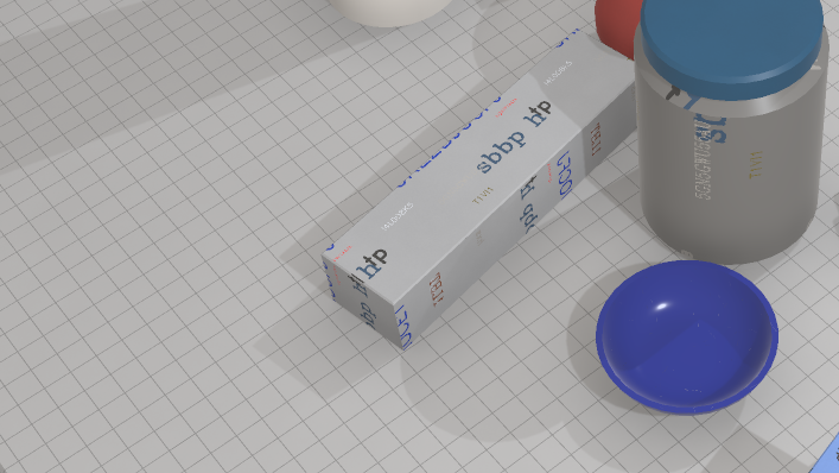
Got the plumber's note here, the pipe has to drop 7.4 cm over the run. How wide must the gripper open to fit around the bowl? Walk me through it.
Depth ≈ 79.1 cm
Endpoints: (596, 338), (777, 338)
Apparent size = 777 - 596 = 181 px
Focal length ≈ 1770 px
Physical size = depth * apparent size / focal length = 79.1 * 181 / 1770 = 8.1 cm
